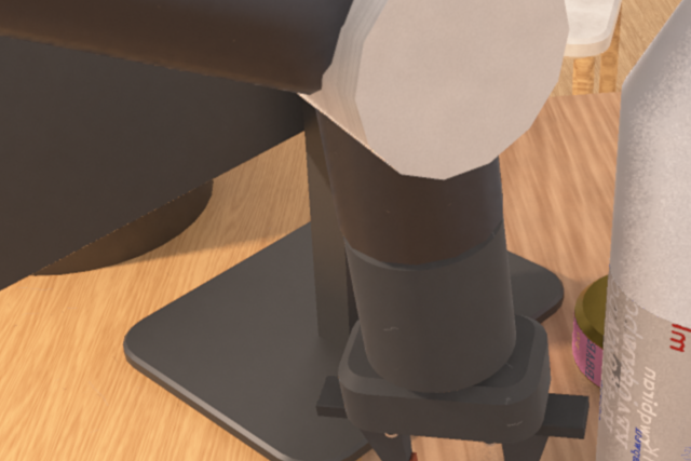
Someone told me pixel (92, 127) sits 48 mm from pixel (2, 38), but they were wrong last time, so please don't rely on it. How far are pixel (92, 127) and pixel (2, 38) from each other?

Roughly 66 mm

